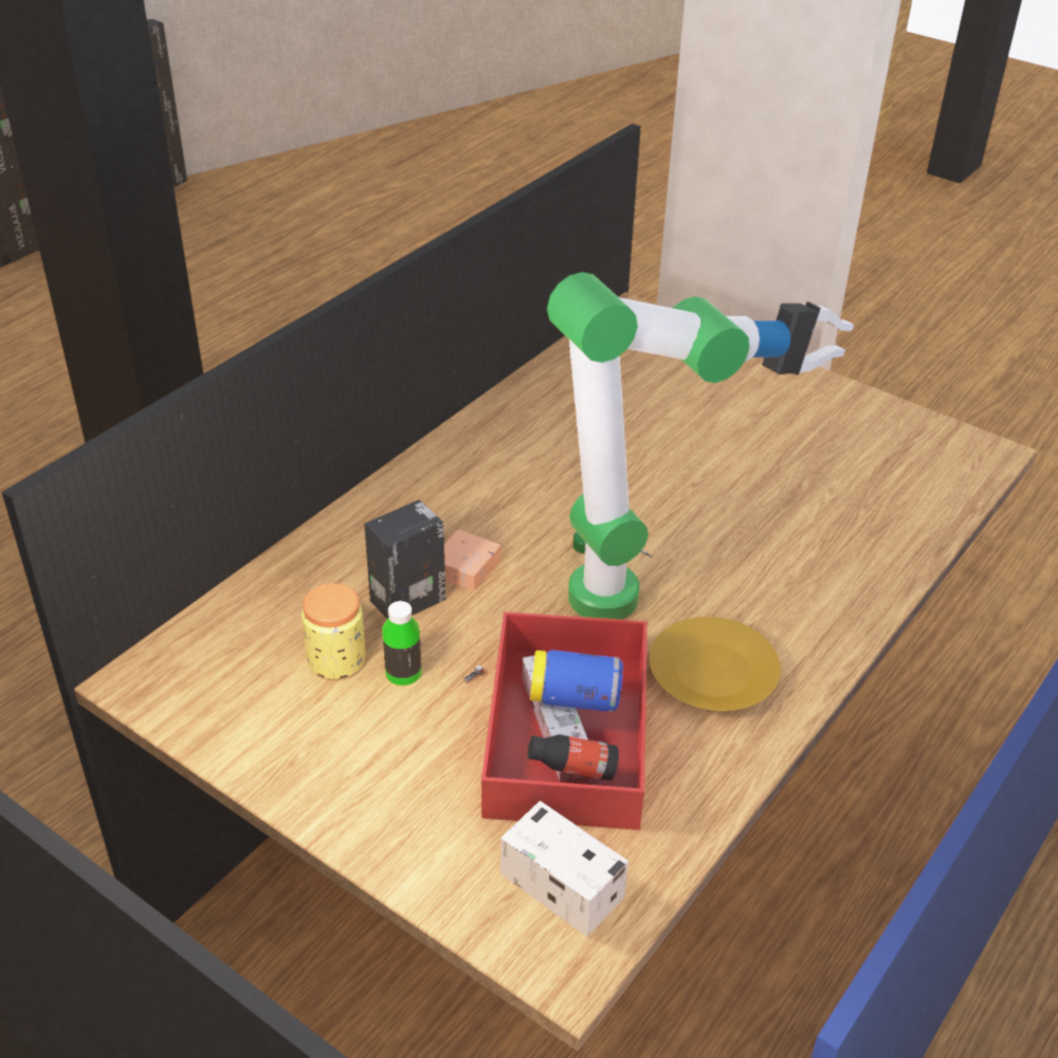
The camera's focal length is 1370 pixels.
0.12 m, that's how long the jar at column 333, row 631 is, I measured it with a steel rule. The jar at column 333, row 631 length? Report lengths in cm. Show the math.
Physical span = 12.0 cm (your figure)
Answer: 12.0 cm
